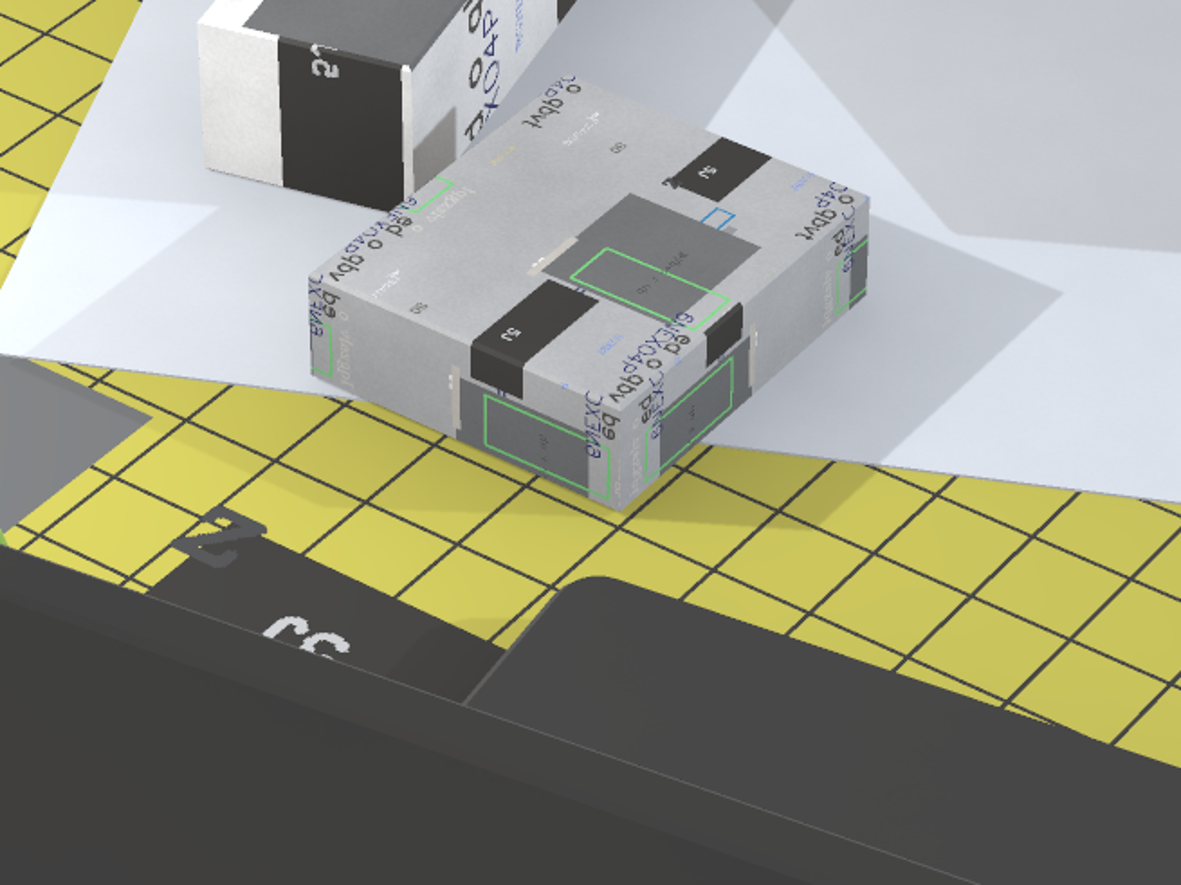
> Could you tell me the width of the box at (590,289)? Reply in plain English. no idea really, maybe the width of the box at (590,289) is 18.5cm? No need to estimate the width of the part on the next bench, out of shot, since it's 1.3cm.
The span of the box at (590,289) from edge to edge is 7.9cm.
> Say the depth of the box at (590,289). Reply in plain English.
The box at (590,289) has a depth from the camera of 104.3cm.
